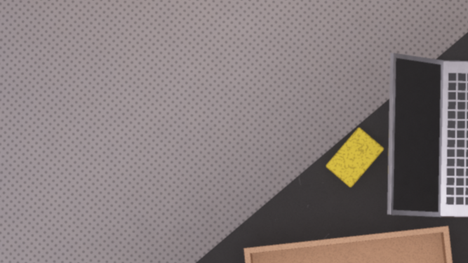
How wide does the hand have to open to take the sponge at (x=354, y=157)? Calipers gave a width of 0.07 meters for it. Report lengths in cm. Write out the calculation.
Real size: about 7.0 cm (from the question)
There's nothing to calculate: the width is 7.0 cm.
